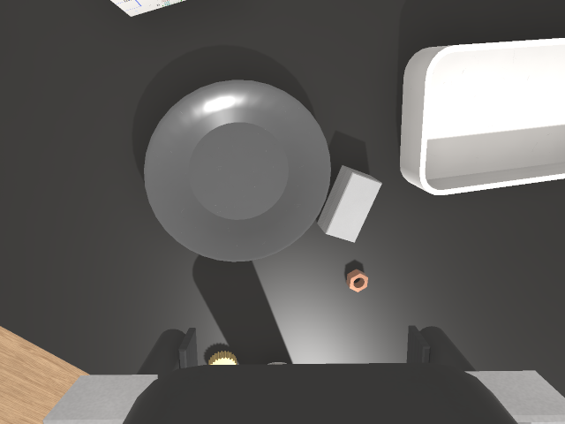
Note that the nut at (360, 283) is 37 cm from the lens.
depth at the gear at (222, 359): 36 cm
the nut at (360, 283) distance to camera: 37 cm
